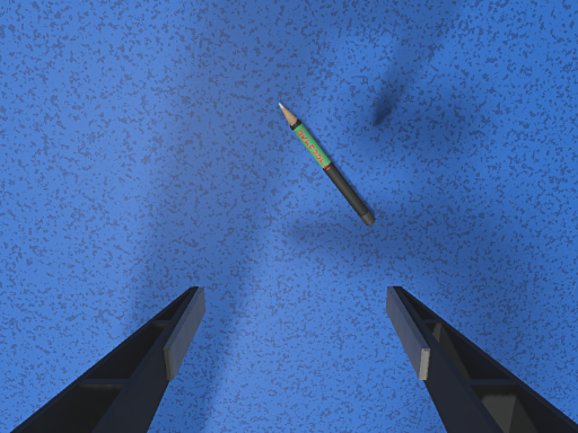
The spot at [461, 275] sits 0.234 metres from the camera.
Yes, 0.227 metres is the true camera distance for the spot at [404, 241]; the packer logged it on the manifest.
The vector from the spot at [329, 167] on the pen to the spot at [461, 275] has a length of 0.118 metres.
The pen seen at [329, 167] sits 0.207 metres from the camera.
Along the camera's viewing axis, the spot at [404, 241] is 0.227 metres out.
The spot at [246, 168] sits 0.213 metres from the camera.
